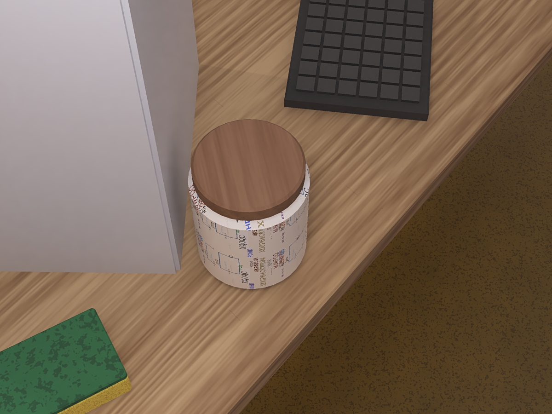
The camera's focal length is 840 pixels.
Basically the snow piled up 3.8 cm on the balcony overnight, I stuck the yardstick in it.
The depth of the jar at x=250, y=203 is 58 cm.
